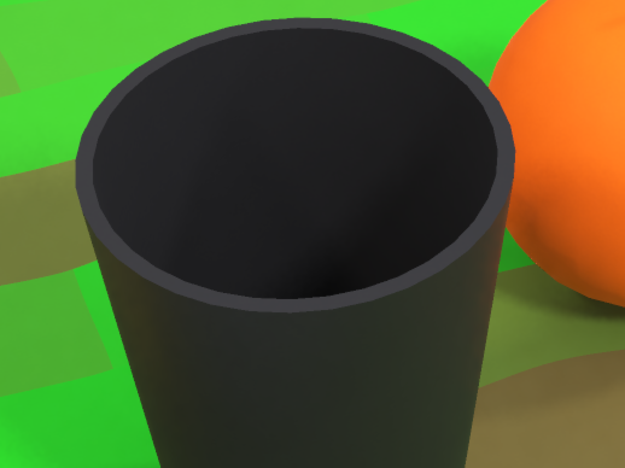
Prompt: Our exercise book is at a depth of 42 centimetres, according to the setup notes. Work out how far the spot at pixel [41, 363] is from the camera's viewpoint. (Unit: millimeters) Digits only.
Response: 525

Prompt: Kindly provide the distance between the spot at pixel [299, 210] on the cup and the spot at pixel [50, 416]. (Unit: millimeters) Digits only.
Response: 83

